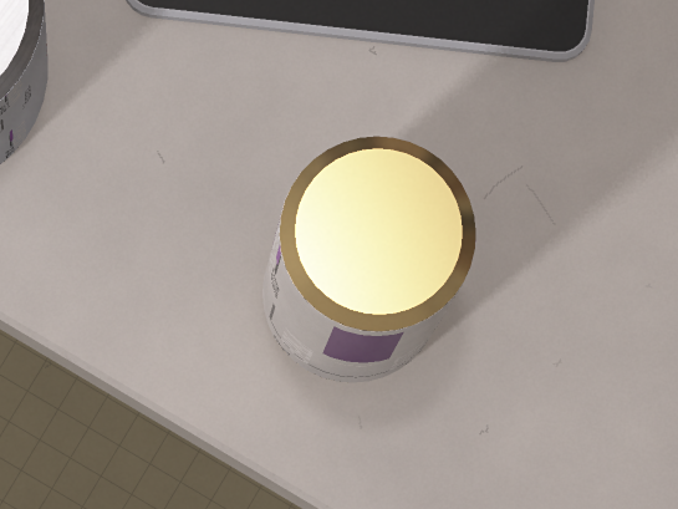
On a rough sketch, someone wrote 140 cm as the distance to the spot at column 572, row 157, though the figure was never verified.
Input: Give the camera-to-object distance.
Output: The spot at column 572, row 157 has a depth from the camera of 135 cm.
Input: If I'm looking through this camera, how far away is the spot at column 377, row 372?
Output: The distance from the camera to the spot at column 377, row 372 is 132 cm.
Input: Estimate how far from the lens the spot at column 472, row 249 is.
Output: The range from the camera to the spot at column 472, row 249 is 121 cm.
